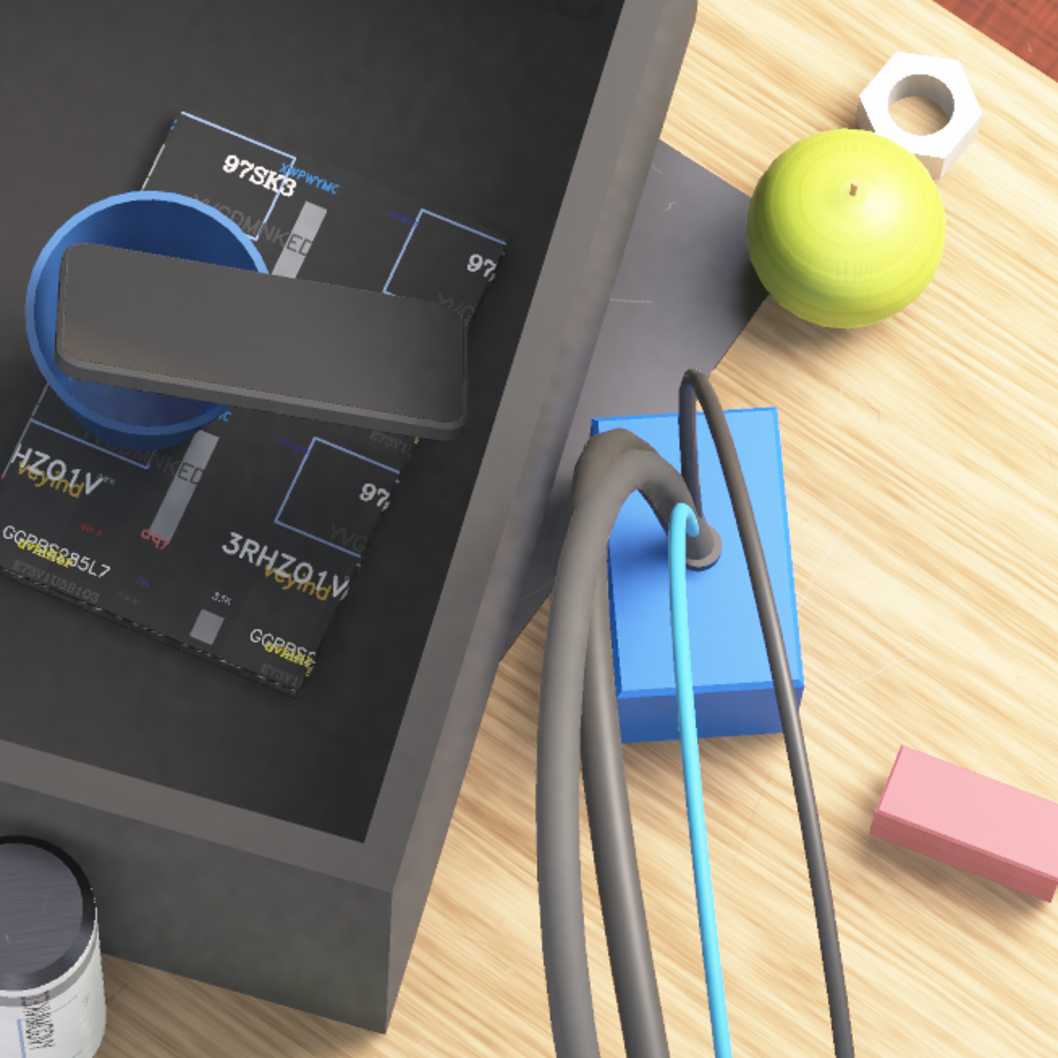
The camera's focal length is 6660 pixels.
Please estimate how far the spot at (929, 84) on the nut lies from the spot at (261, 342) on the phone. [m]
0.3 metres
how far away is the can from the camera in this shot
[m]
2.17 metres
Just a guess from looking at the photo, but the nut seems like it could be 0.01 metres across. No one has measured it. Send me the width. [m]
0.04 metres
